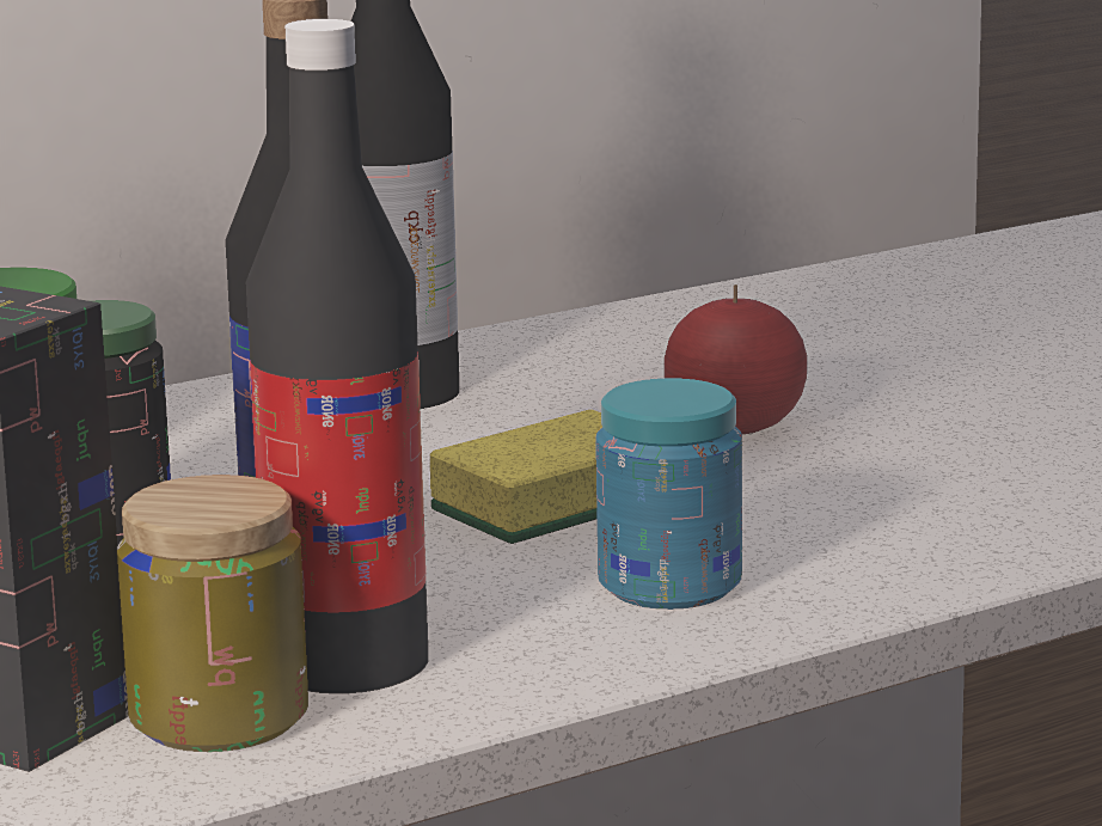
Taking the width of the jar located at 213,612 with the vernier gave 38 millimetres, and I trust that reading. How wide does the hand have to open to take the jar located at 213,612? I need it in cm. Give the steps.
True size = 3.8 cm (as stated)
There's nothing to calculate: the width is 3.8 cm.
